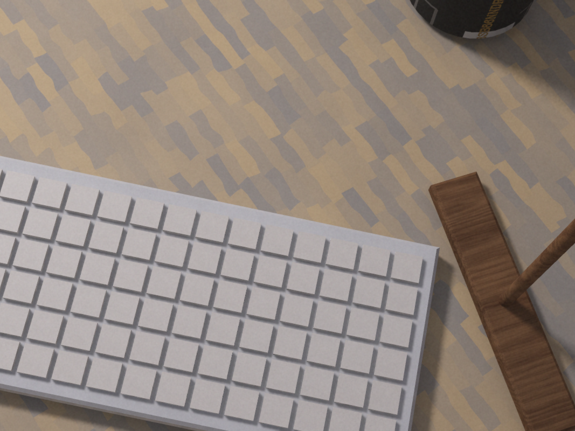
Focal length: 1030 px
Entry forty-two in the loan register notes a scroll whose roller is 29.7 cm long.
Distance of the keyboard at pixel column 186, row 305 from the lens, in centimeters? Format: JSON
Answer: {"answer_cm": 57.4}
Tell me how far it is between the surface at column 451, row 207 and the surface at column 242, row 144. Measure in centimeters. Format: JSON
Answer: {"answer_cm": 13.2}
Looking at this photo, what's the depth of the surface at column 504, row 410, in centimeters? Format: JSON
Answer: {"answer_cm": 57.8}
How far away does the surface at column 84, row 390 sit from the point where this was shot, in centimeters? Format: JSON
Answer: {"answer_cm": 55.6}
